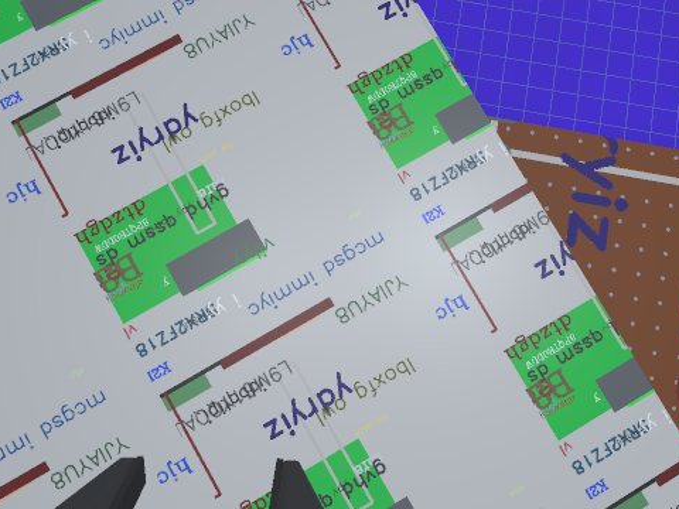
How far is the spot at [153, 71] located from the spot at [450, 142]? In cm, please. 9.9 centimeters
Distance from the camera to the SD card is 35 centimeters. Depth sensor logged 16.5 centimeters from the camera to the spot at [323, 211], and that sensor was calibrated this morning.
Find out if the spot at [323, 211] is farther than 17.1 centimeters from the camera no
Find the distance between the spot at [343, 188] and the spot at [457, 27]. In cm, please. 6.3 centimeters
